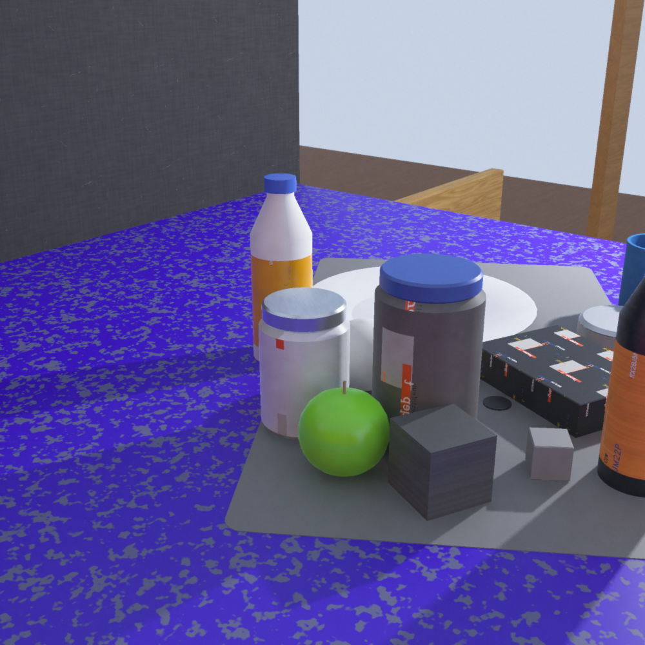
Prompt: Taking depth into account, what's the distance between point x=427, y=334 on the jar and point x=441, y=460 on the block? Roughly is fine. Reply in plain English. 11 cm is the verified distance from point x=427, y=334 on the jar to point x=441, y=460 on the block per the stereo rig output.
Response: The segment joining point x=427, y=334 on the jar and point x=441, y=460 on the block has a length of 11 cm.

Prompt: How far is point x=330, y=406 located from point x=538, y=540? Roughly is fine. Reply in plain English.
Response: A string stretched from point x=330, y=406 to point x=538, y=540 would measure 20 cm.

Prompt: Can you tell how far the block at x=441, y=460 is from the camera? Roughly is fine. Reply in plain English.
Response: The camera is separated from the block at x=441, y=460 by 67 cm.

